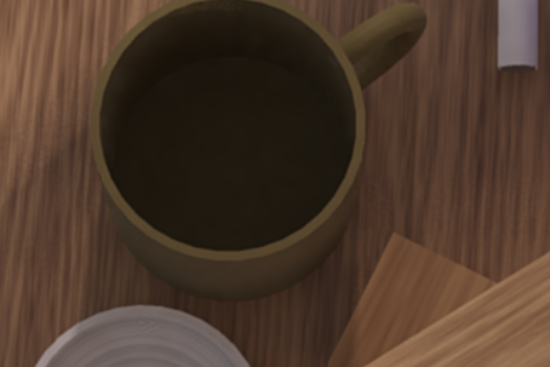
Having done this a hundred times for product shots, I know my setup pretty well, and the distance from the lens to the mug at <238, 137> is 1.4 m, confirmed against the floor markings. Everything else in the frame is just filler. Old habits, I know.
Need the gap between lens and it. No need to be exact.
1.4 m.
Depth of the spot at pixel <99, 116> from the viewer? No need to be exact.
Approximately 1.3 m.
